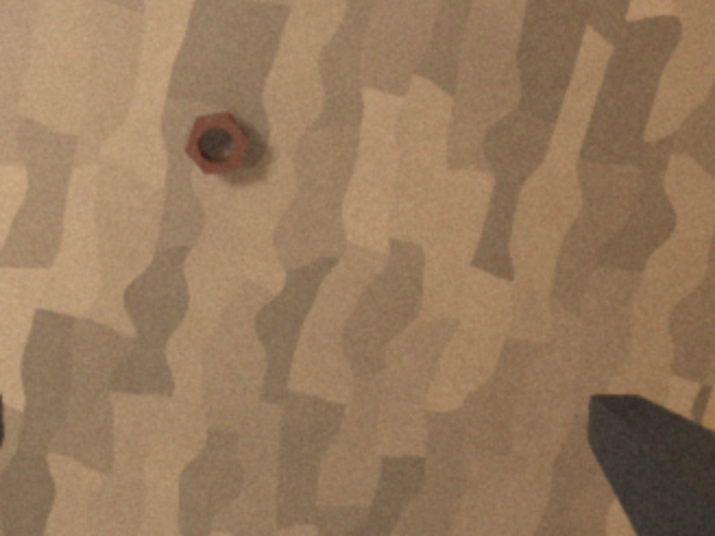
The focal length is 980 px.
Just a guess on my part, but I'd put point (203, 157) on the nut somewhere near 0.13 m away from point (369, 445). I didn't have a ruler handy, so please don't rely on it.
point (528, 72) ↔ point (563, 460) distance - 0.197 m
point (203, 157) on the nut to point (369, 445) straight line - 0.169 m
